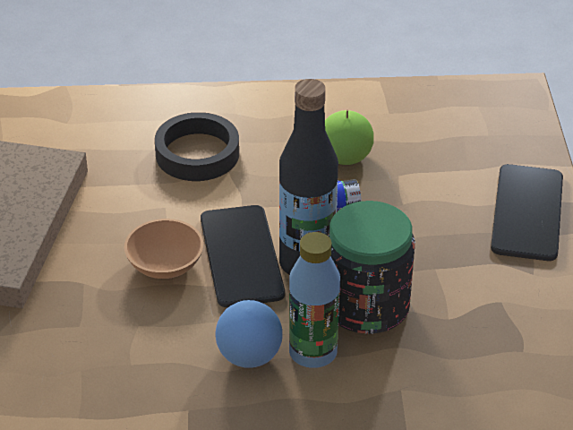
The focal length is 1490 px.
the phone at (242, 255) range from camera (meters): 1.6
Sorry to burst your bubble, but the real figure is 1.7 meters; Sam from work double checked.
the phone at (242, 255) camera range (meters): 1.7
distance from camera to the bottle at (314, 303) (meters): 1.52
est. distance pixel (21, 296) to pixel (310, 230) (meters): 0.32
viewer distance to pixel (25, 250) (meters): 1.67
